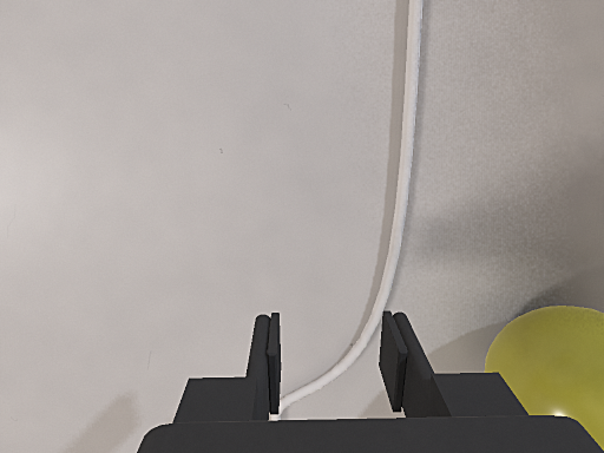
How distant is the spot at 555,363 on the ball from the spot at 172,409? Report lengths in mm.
approximately 176 millimeters

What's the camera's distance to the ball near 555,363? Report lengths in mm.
approximately 134 millimeters

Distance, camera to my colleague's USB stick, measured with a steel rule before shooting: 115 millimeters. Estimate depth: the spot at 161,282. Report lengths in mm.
approximately 175 millimeters

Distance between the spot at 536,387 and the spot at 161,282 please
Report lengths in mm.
approximately 157 millimeters

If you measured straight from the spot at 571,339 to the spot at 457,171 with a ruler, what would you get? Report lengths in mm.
approximately 75 millimeters

